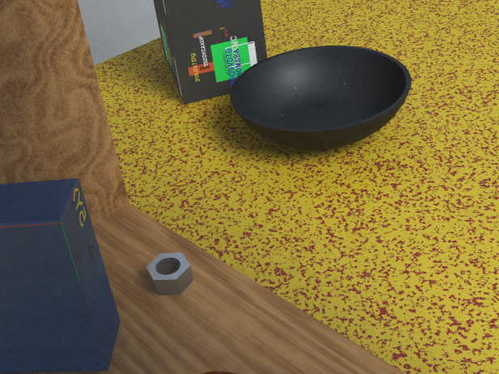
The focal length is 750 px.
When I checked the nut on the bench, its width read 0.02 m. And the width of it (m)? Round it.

0.02 m.

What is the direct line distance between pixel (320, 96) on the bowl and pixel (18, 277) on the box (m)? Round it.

About 0.28 m.

